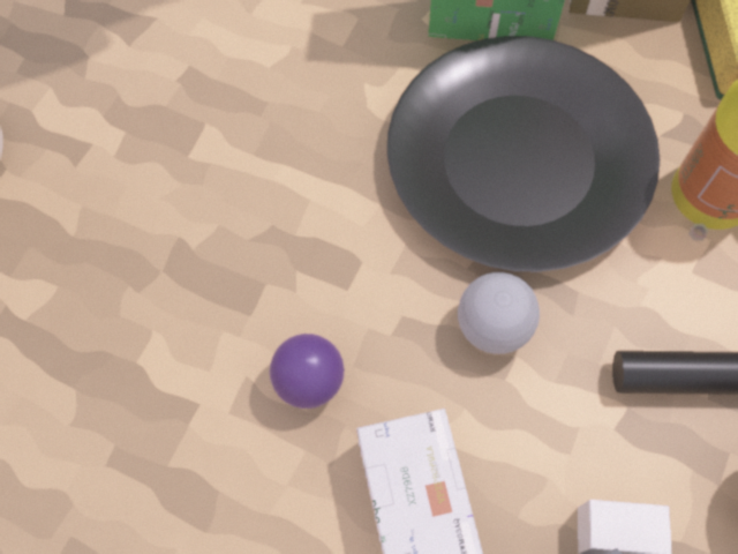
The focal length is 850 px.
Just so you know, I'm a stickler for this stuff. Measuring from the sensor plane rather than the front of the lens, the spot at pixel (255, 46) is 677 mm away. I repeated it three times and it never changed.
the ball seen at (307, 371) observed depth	525 mm.
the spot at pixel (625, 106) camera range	629 mm.
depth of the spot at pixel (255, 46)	677 mm.
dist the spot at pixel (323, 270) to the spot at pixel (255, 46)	202 mm.
